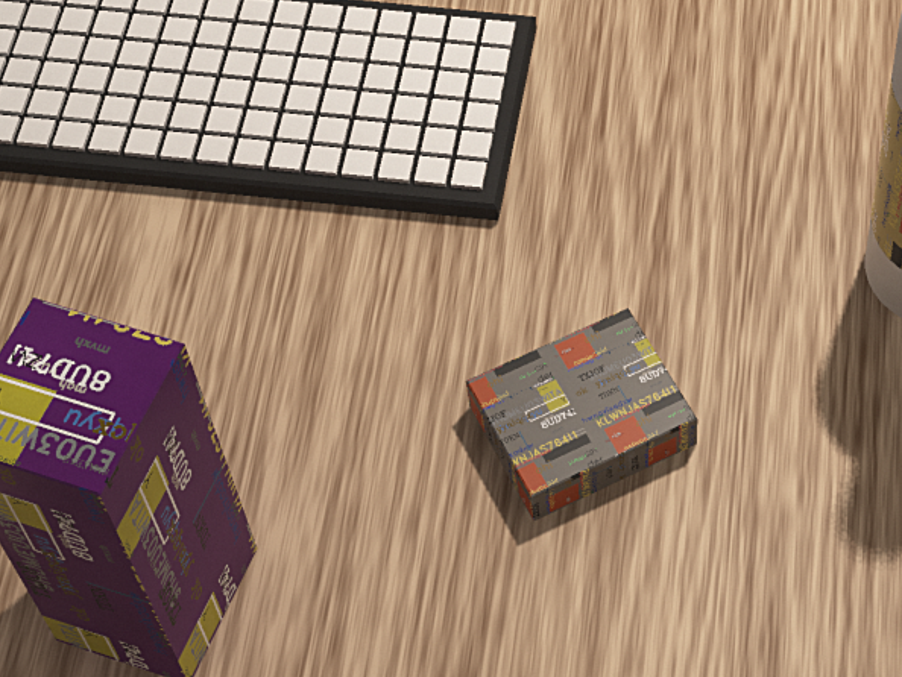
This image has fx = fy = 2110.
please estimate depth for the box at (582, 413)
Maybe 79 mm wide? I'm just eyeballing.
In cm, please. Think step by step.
True size ≈ 9.1 cm
Edges: (495, 453), (667, 371)
Size in the image = sqrt((667 - 495)^2 + (453 - 371)^2) = 191 px
Distance = focal length * true size / size in the image = 2110 * 9.1 / 191 = 100.5 cm
